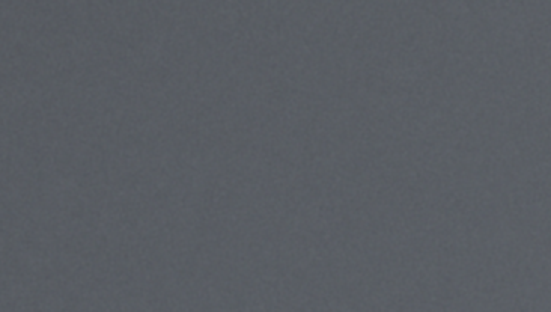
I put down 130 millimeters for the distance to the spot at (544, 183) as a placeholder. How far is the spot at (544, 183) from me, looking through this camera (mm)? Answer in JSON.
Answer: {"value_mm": 372}
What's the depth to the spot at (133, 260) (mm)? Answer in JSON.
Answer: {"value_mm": 365}
